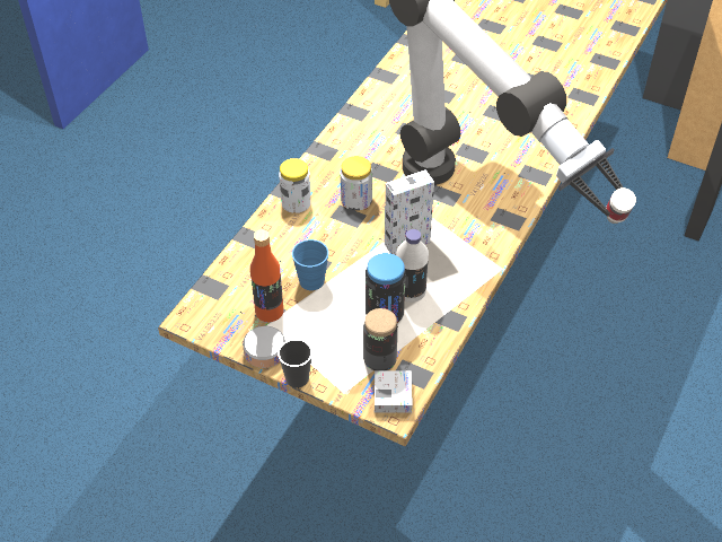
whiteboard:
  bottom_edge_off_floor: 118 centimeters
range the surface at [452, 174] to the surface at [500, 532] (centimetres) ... 93
